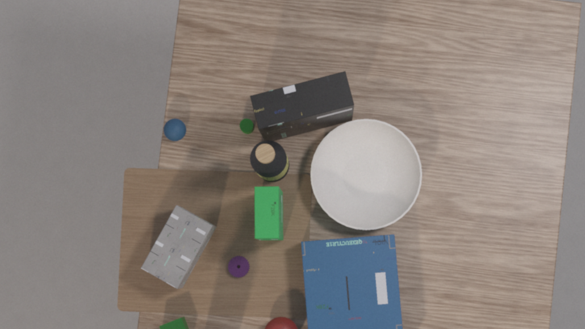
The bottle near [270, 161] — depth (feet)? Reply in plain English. Maybe 6.2 feet.
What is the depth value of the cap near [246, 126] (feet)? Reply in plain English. 6.9 feet from the camera.
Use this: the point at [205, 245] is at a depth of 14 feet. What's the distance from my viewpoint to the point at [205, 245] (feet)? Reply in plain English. 14 feet from the camera.
